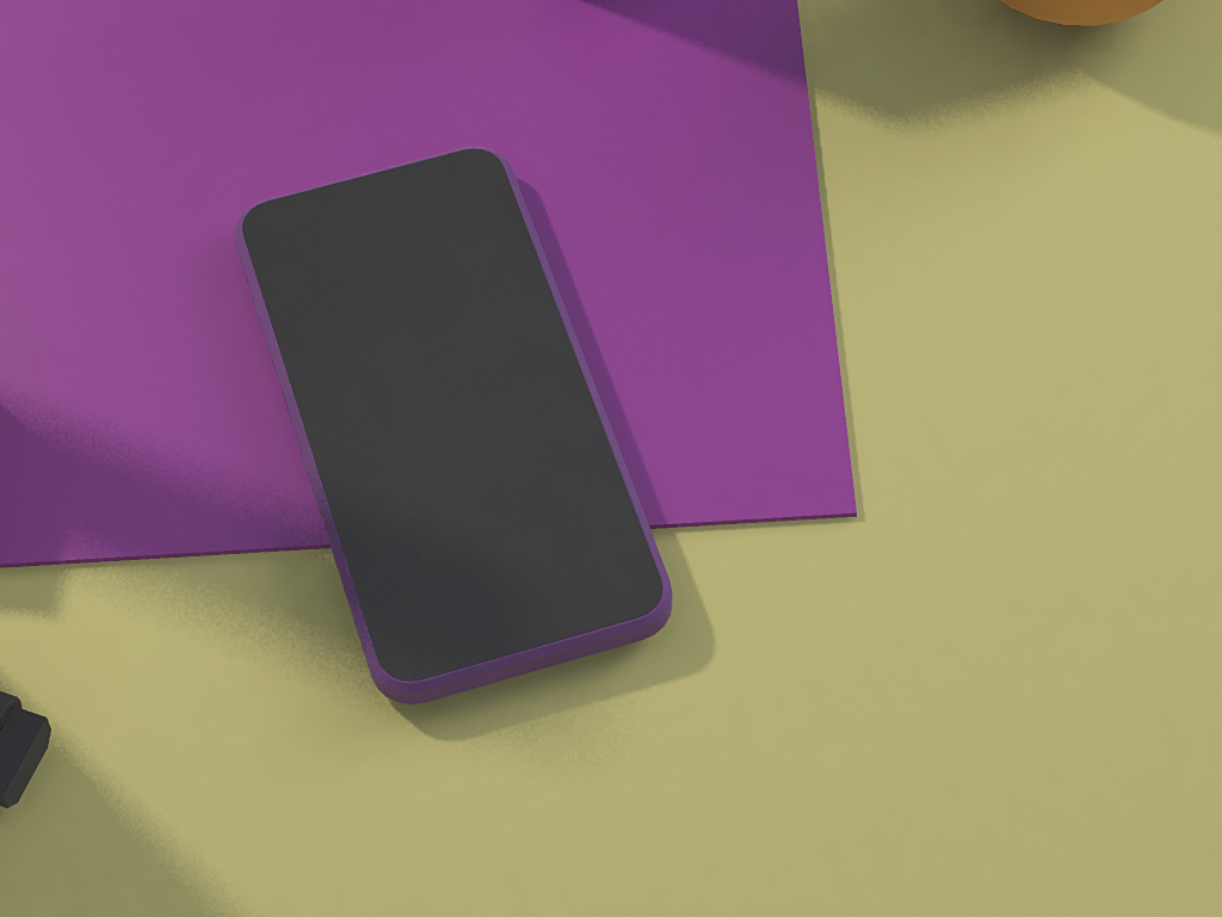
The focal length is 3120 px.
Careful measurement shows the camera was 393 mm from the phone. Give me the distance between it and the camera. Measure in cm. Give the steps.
Distance ≈ 39.3 cm (from the question)
No estimate is needed, so the answer is 39.3 cm.
